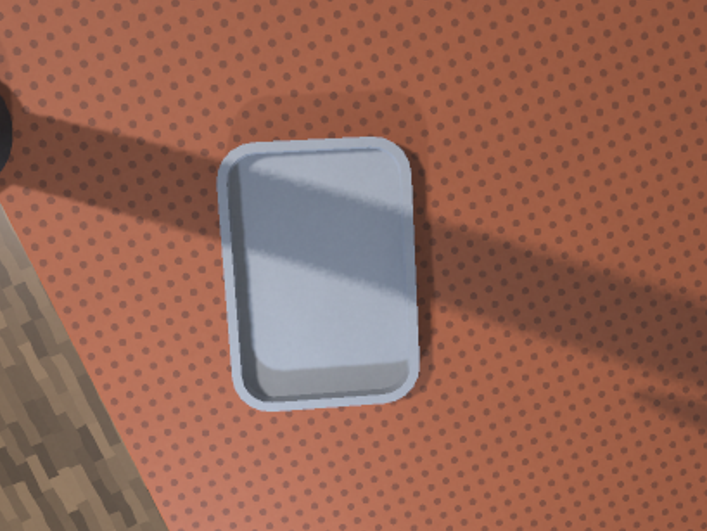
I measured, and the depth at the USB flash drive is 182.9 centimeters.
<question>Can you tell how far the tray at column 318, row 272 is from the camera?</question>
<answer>39.4 centimeters</answer>
